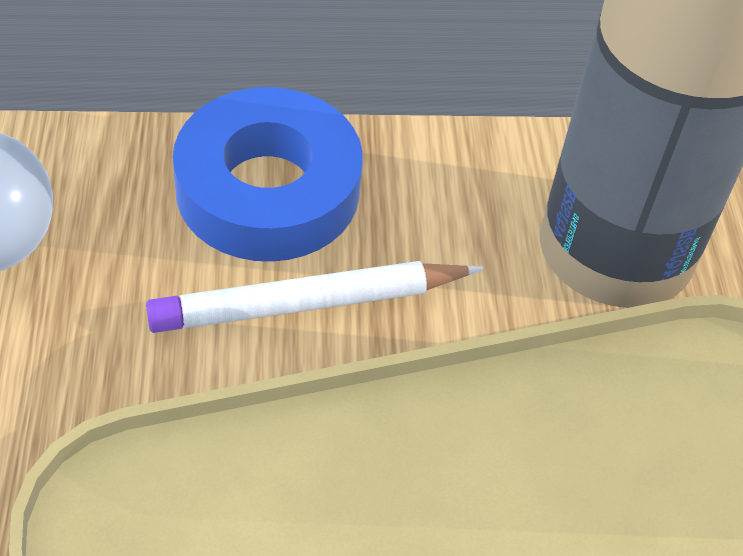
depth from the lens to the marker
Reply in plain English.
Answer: The depth is 40.9 cm.
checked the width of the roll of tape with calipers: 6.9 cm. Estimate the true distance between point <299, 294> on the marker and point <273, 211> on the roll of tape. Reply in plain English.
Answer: I get 3.3 cm.
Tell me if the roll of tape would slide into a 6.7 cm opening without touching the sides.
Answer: No
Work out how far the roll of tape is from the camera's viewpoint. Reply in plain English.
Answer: 43.9 cm from the camera.
